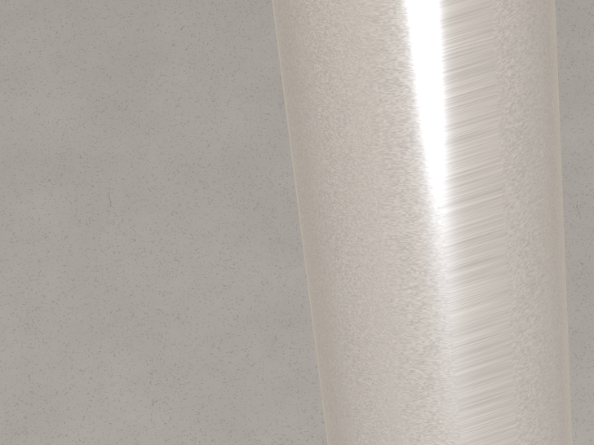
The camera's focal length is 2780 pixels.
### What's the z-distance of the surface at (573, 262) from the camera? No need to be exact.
223 centimetres.

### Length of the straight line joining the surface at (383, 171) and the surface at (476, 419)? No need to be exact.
10 centimetres.

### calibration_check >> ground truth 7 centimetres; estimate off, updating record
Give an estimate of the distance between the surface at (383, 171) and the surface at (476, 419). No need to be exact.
7 centimetres.

